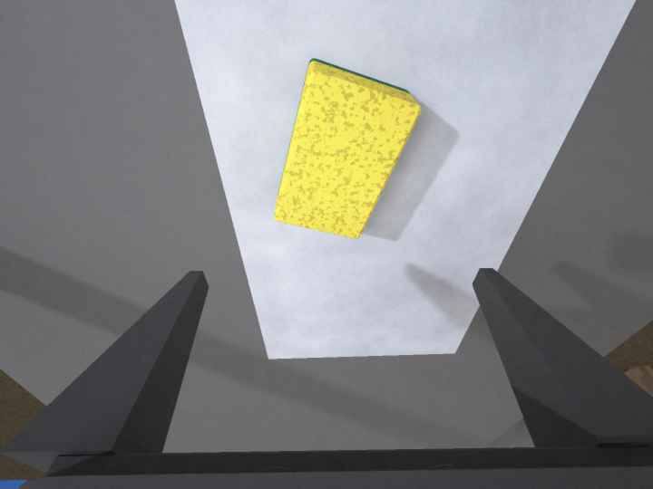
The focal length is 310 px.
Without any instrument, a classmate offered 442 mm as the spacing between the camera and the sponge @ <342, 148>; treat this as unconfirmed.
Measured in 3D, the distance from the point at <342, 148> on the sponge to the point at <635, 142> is 188 mm.
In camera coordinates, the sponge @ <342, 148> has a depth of 159 mm.
